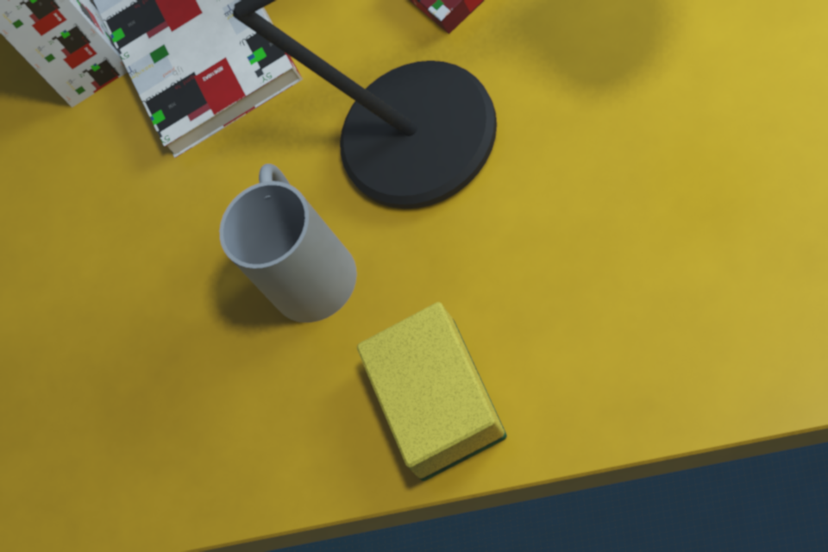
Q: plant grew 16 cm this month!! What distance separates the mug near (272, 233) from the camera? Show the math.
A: True size ≈ 12.1 cm
Edge pixels: (238, 195), (339, 308)
Apparent size = √((339 − 238)² + (308 − 195)²) = 152 px
Focal length ≈ 2040 px
Distance from the camera = focal length × true size / apparent size = 2040 × 12.1 / 152 = 162.4 cm
